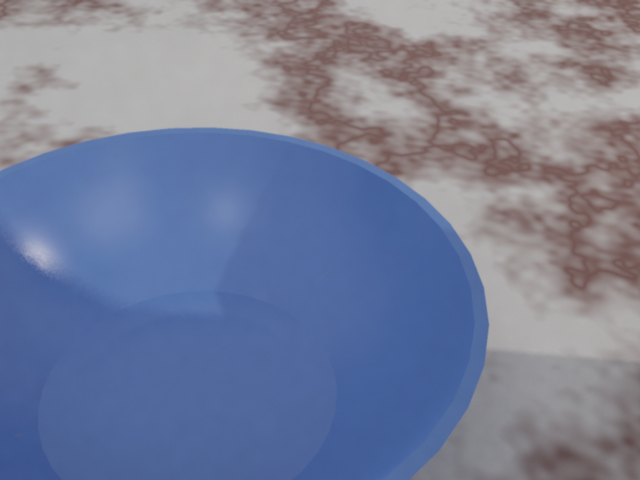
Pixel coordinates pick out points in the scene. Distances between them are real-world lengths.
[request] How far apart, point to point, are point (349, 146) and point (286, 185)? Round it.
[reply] 8 cm.
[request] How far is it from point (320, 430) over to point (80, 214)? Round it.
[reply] 9 cm.
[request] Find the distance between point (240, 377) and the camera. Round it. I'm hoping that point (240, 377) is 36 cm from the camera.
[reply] 19 cm.
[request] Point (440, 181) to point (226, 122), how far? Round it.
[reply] 9 cm.
